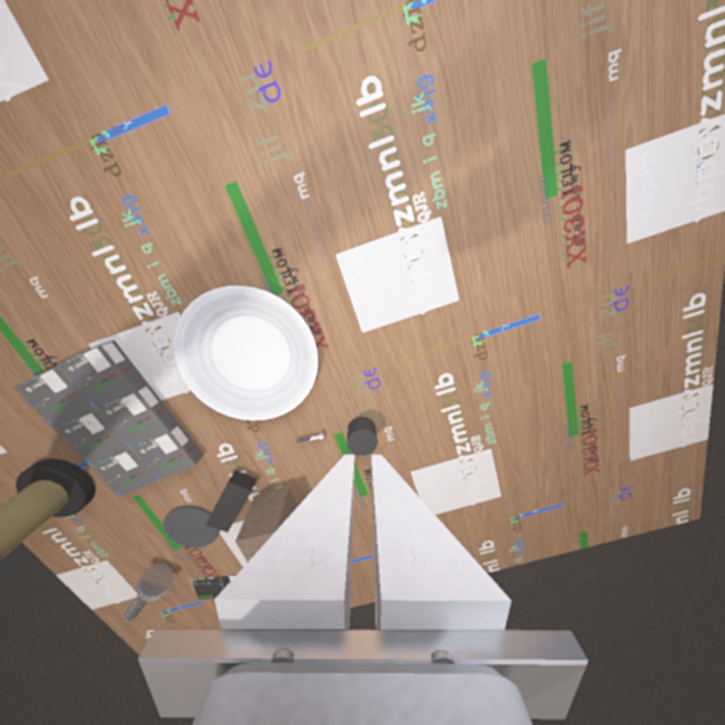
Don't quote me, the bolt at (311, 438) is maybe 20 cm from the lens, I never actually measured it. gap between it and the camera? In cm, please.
39.2
